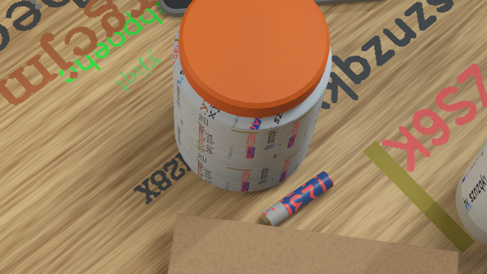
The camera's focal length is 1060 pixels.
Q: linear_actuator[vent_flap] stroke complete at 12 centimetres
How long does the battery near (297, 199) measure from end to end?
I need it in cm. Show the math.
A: Depth ≈ 59.5 cm
Opposite edges: (264, 222), (330, 177)
Span in pixels = sqrt((330 - 264)^2 + (222 - 177)^2) = 80 px
Actual span = depth * span in pixels / focal length = 59.5 * 80 / 1060 = 4.5 cm
